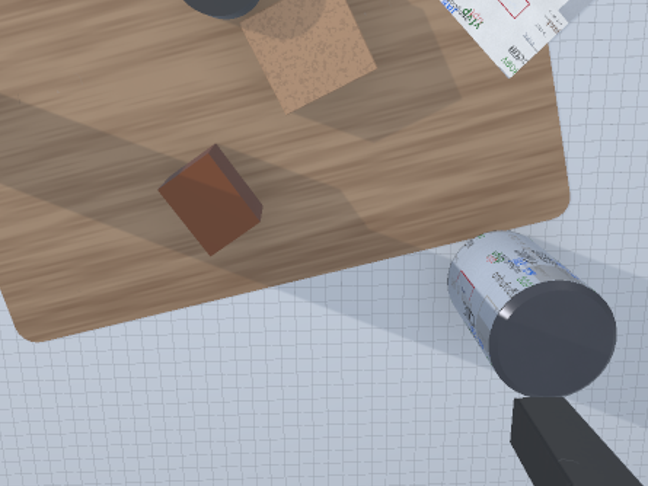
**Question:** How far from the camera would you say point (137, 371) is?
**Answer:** Approximately 48.8 centimetres.

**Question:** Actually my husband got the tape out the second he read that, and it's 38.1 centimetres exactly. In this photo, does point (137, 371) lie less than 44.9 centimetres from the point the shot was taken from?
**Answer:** Yes.

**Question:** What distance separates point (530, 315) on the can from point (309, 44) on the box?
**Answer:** Approximately 16.1 centimetres.

